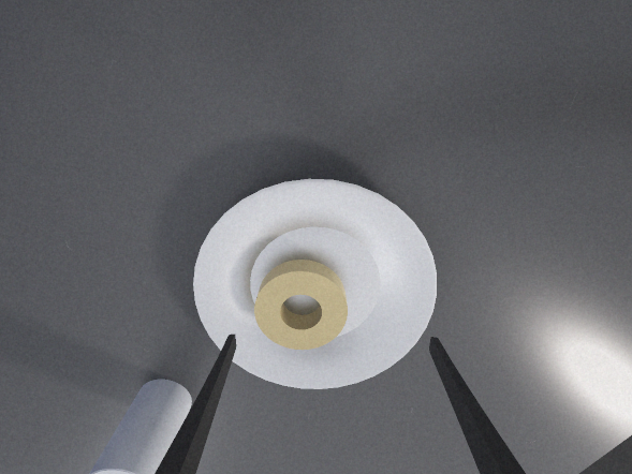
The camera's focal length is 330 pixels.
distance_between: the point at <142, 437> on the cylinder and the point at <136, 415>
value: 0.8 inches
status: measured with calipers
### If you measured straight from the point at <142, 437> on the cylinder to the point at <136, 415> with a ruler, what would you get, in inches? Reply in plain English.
Straight-line distance, the point at <142, 437> on the cylinder to the point at <136, 415>: 0.8 inches.

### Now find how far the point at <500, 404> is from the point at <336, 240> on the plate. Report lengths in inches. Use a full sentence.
The Euclidean distance from the point at <336, 240> on the plate to the point at <500, 404> measures 8.8 inches.

